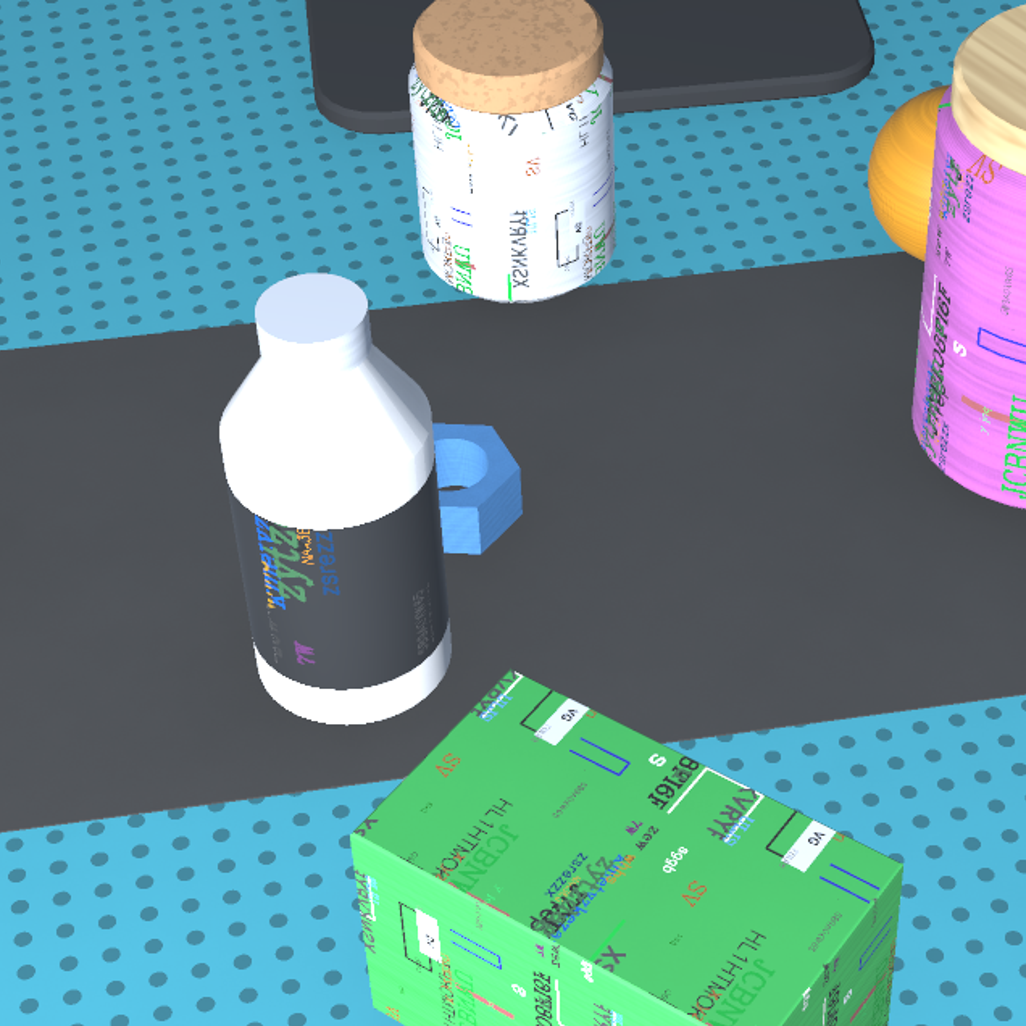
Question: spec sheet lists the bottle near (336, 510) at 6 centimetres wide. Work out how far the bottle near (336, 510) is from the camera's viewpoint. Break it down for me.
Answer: Actual span ≈ 6.0 cm, as given
Endpoints: (232, 513), (435, 483)
Apparent span = √((435 - 232)² + (513 - 483)²) = 205 px
Focal length ≈ 2540 px
Depth = focal length × actual span / apparent span = 2540 × 6.0 / 205 = 74.3 cm
